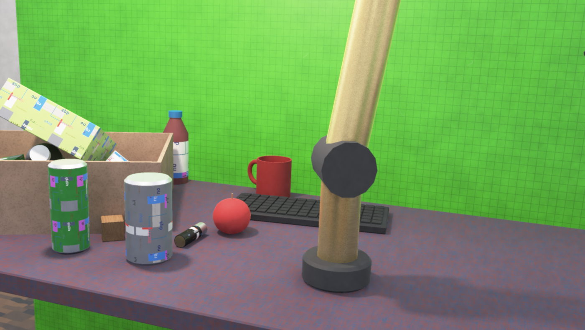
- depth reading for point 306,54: 1359 mm
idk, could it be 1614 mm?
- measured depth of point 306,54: 1359 mm
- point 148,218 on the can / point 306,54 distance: 718 mm
